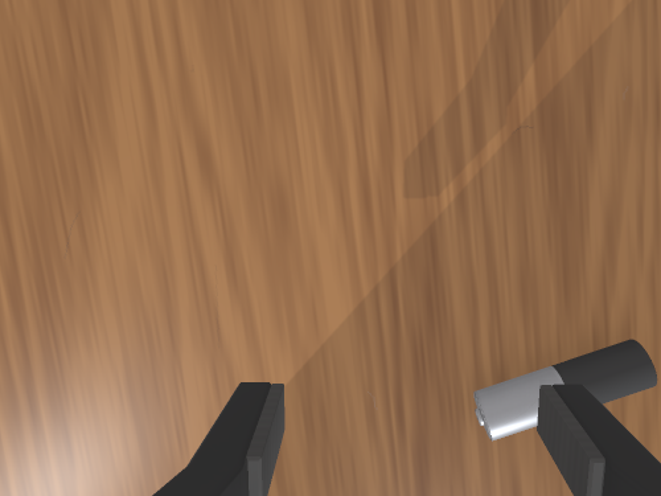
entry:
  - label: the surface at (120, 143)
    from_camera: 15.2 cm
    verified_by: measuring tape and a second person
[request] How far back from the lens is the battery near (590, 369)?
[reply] 14.8 cm
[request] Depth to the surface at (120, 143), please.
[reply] 15.2 cm
